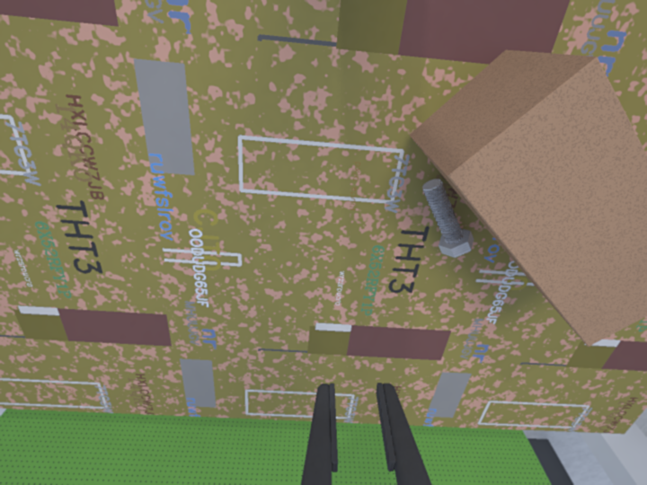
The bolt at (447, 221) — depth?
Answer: About 29.3 cm.
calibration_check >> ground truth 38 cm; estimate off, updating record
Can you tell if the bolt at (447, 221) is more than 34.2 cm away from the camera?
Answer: yes
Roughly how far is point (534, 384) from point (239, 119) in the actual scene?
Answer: 56.4 cm
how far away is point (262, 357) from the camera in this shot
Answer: The depth is 51.2 cm.
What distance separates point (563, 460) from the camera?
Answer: It's 261 cm away.
